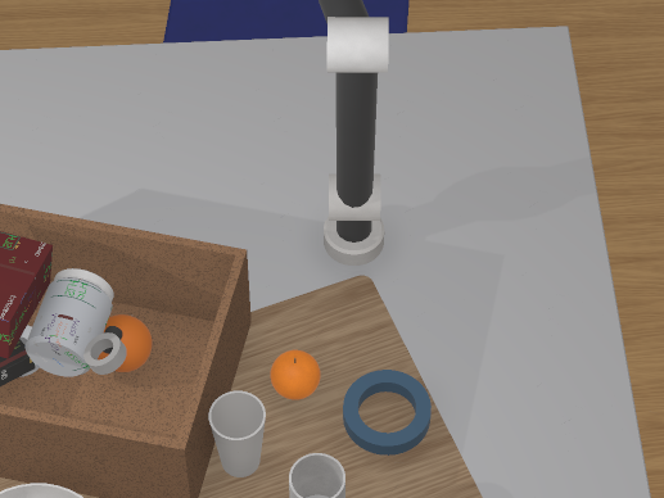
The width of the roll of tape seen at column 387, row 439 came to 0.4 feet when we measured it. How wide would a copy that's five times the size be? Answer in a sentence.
That would be 2 feet.

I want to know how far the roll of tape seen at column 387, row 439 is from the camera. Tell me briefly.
8.7 feet from the camera.

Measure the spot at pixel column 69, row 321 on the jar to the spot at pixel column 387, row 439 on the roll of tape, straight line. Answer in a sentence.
It comes to 1.5 feet.

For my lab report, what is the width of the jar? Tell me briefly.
0.3 feet

